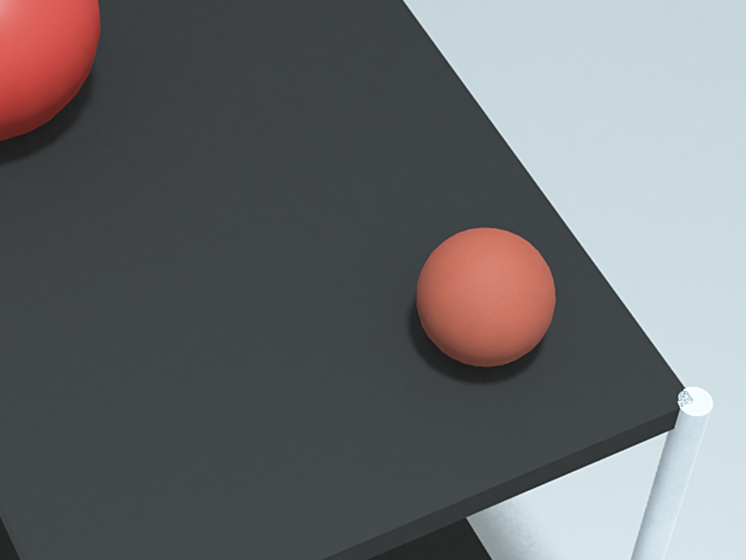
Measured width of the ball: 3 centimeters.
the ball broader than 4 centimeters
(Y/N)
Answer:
N
